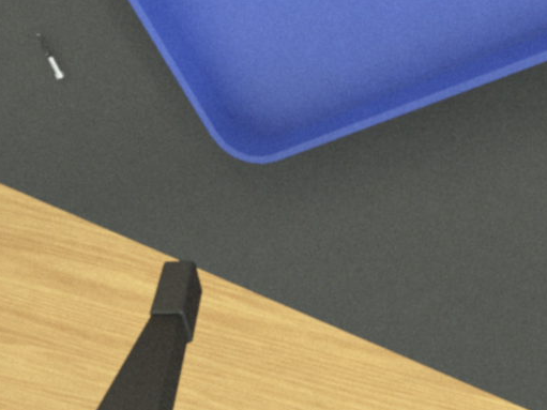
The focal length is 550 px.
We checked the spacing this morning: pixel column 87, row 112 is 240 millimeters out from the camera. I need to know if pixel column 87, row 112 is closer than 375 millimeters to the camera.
Yes

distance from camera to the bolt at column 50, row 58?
227 millimeters

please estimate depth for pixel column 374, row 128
206 millimeters

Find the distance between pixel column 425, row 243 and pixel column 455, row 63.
79 millimeters

